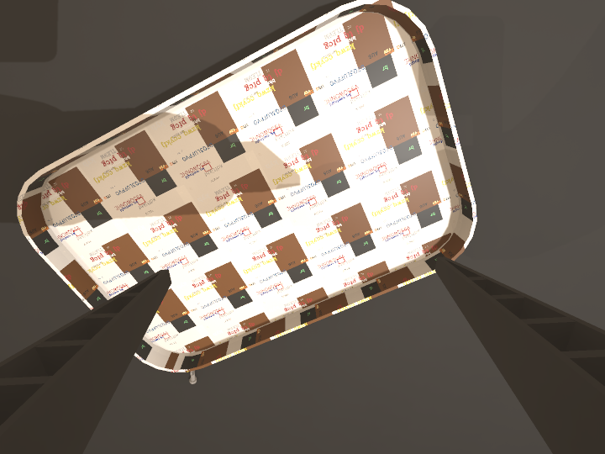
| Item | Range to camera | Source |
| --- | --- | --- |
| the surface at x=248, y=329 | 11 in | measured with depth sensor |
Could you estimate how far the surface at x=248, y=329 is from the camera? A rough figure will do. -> 11 in
